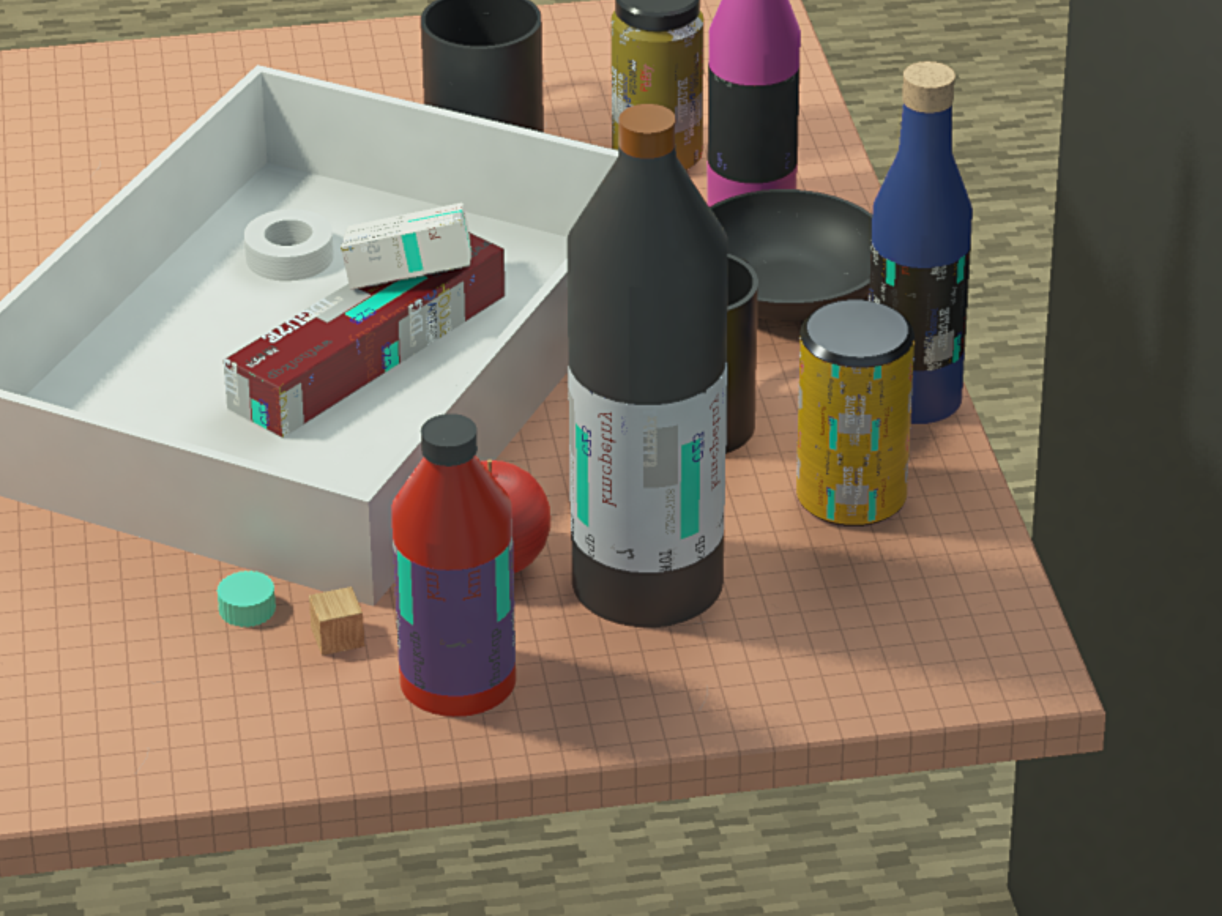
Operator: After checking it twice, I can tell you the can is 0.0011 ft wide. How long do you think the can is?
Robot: Around 0.4 ft
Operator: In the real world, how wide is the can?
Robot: It looks closer to 0.2 ft, so I'd double-check that 0.0011 ft.
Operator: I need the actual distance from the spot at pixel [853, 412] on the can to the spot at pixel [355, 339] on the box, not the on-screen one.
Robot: Around 1.1 ft
